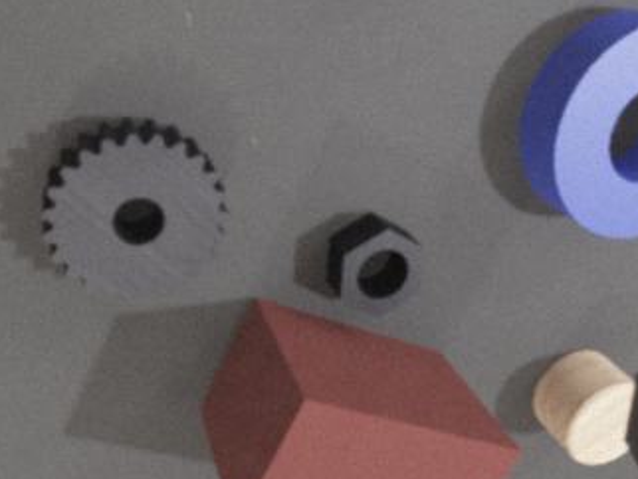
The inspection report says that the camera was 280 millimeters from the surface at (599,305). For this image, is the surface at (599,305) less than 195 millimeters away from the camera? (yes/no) No
